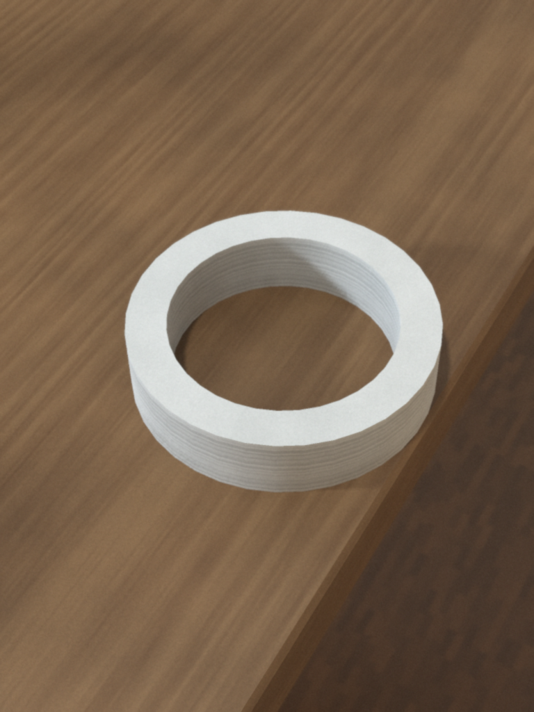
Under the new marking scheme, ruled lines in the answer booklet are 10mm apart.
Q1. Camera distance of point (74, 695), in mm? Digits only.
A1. 355

